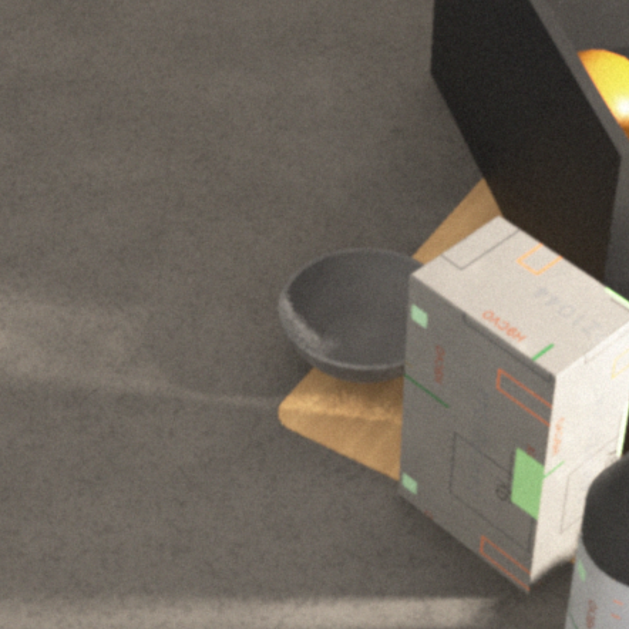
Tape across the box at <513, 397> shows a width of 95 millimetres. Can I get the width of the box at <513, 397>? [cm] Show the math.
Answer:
Actual size ≈ 9.5 cm (from the question)
So the width is 9.5 cm.
